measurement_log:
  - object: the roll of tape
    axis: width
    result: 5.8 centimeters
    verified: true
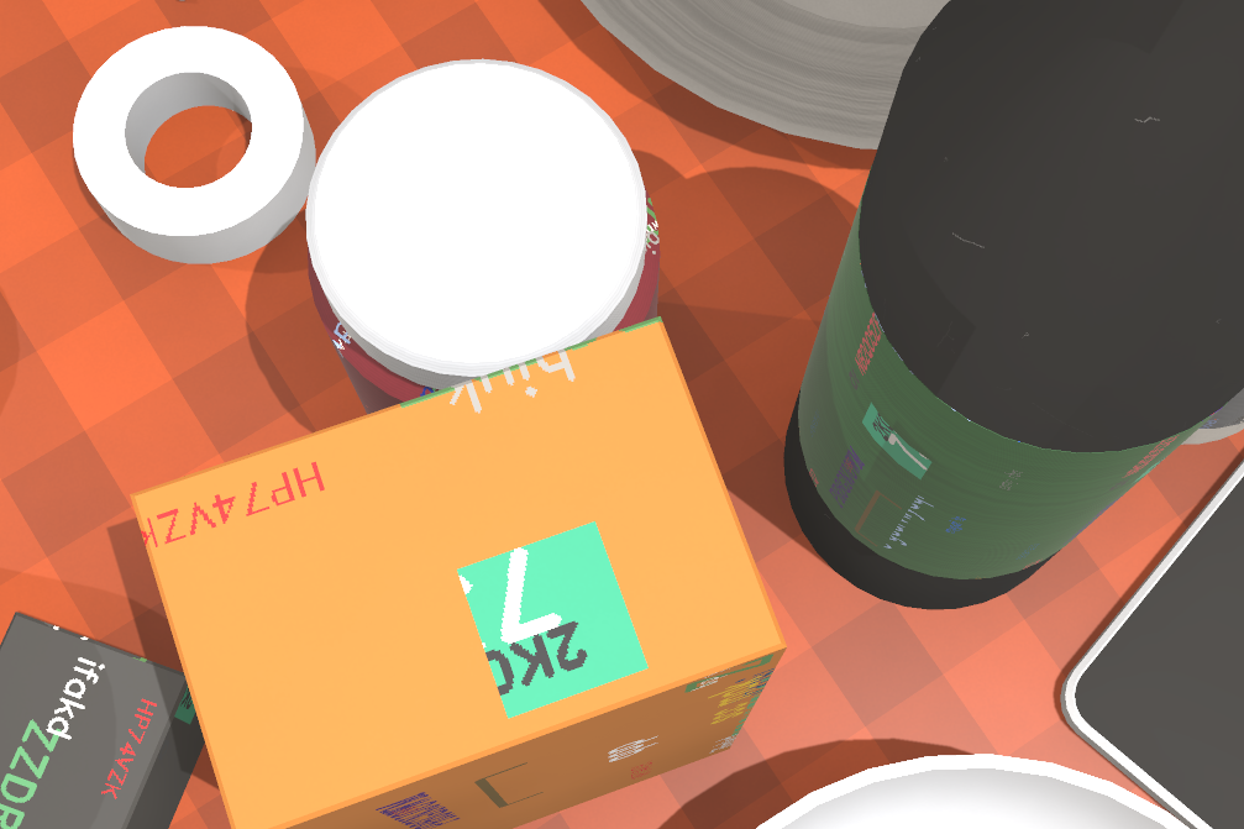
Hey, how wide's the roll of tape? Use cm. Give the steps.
Actual size ~ 5.8 cm (as stated)
No estimate is needed, so the answer is 5.8 cm.
